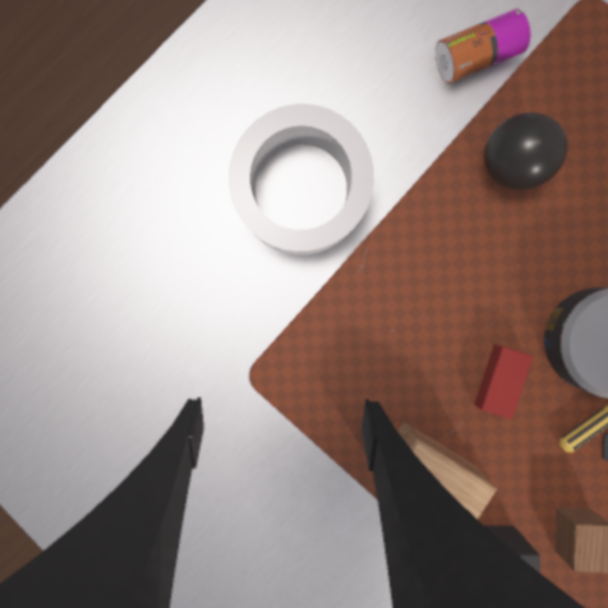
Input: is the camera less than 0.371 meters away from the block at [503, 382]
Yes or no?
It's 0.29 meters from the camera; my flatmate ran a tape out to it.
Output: Yes.
